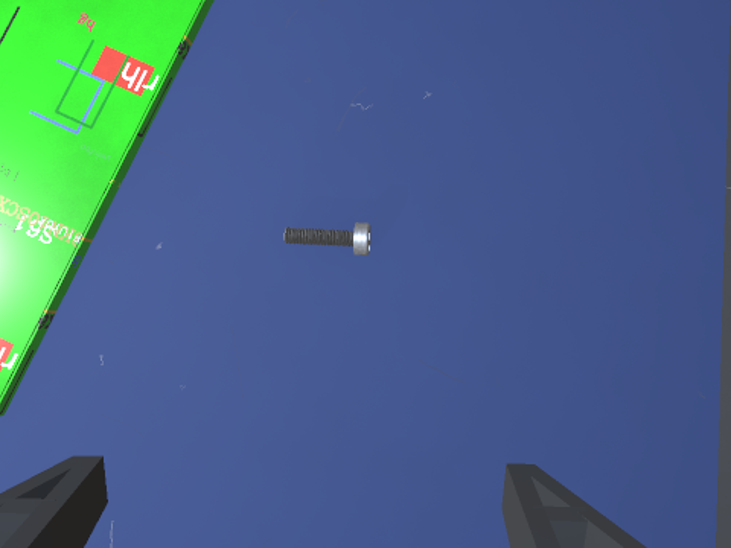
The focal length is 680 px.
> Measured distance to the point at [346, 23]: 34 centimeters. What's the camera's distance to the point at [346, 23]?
34 centimeters
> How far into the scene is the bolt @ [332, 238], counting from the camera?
32 centimeters
